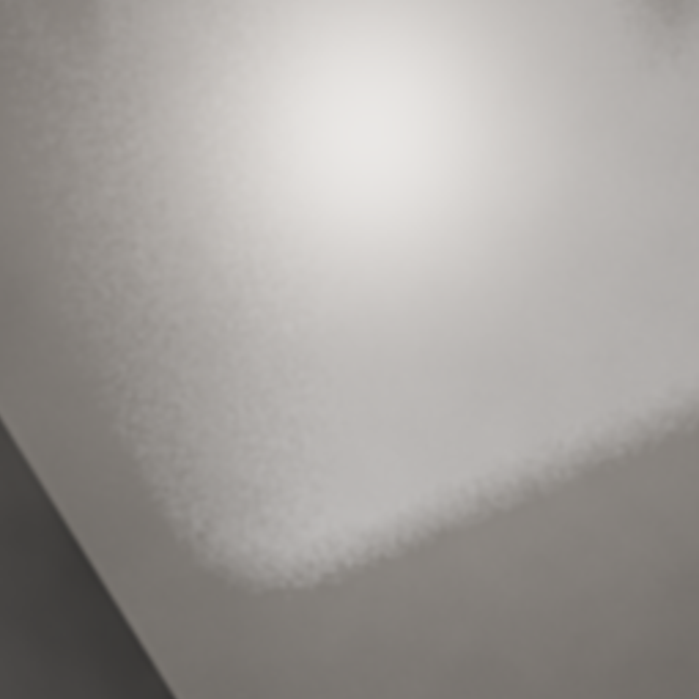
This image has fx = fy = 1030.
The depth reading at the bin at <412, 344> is 0.184m.
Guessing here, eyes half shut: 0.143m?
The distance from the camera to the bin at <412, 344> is 0.184m.
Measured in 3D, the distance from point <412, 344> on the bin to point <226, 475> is 0.042m.
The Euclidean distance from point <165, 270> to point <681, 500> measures 0.104m.
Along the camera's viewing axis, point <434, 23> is 0.172m out.
